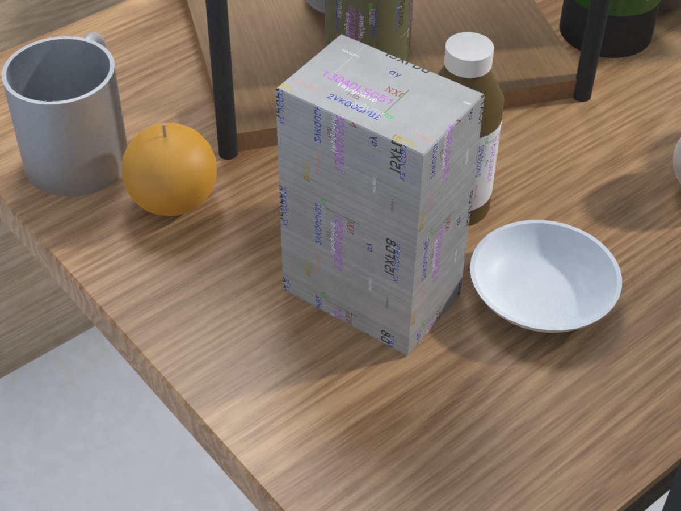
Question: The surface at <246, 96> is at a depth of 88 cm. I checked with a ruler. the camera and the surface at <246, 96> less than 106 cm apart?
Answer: yes

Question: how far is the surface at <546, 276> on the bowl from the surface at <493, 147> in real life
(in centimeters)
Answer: approx. 9 cm

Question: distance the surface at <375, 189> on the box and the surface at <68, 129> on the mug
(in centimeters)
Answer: approx. 25 cm

